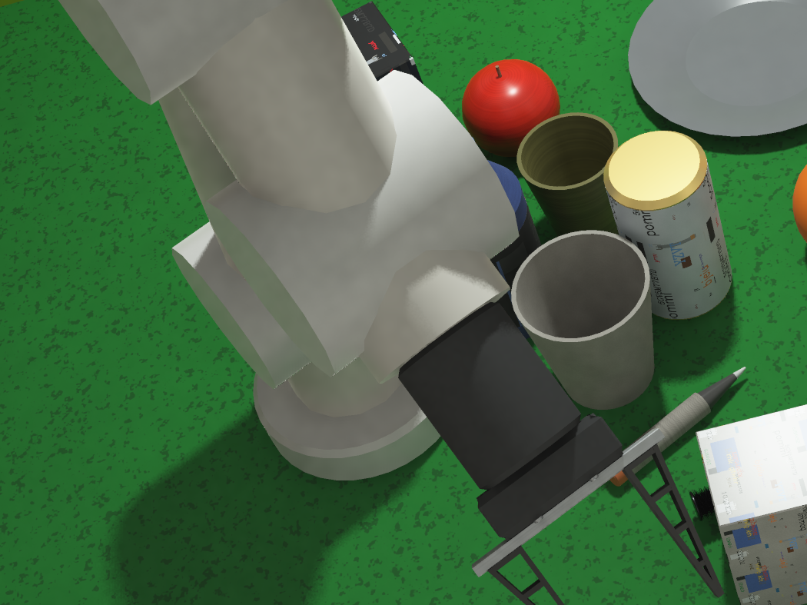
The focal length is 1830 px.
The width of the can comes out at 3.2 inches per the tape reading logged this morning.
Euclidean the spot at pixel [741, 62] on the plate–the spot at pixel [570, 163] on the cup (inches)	8.7
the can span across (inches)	3.2
